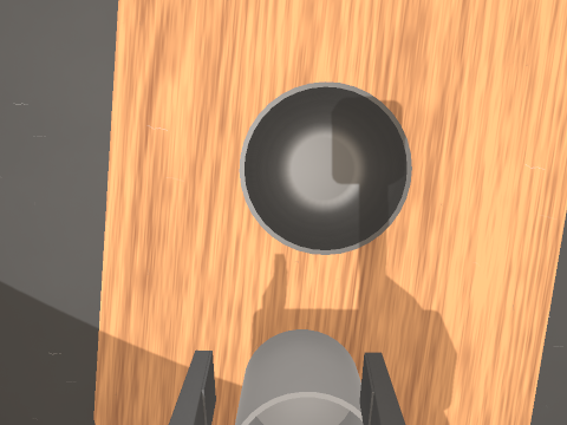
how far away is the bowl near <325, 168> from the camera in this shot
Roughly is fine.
roughly 33cm
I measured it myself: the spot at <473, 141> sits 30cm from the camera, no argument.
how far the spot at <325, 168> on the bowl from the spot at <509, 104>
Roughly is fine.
roughly 12cm
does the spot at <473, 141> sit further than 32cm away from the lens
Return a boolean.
false
